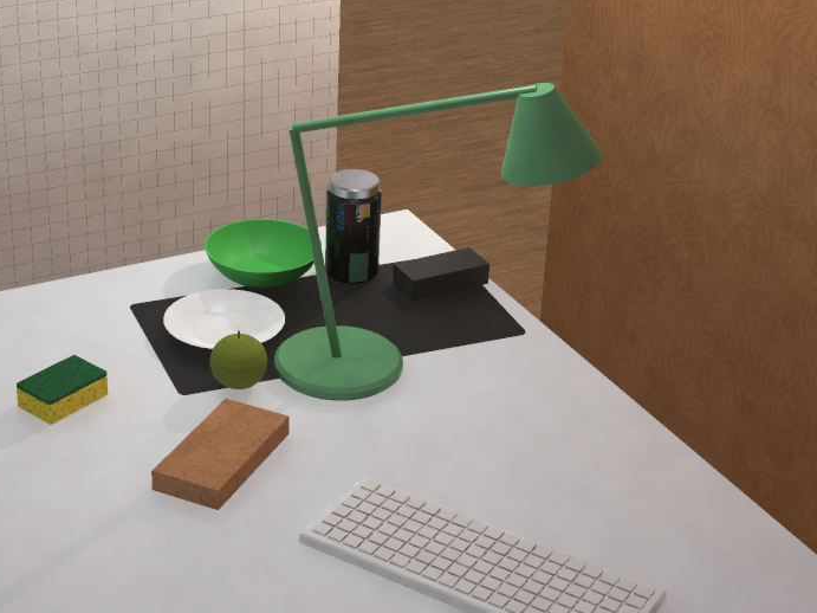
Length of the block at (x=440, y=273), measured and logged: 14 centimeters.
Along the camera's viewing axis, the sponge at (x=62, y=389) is 223 centimeters out.
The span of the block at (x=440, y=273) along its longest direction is 14 centimeters.
